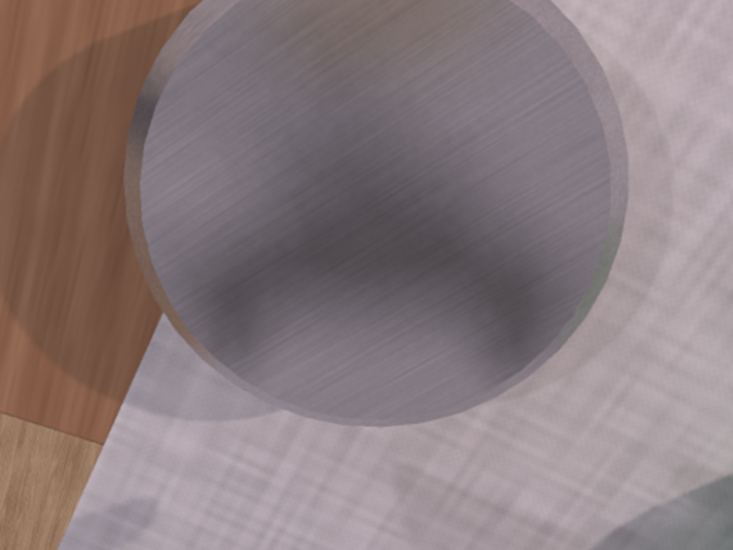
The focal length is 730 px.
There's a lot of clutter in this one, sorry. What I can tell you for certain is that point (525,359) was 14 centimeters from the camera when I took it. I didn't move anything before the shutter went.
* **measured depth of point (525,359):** 14 centimeters
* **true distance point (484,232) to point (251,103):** 4.7 centimeters
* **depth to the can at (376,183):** 12.9 centimeters
